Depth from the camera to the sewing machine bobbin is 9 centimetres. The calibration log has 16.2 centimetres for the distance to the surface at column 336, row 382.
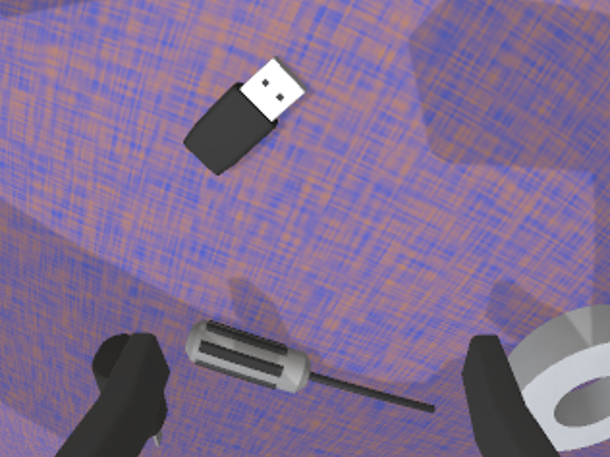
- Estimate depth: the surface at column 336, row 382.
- 16.2 centimetres
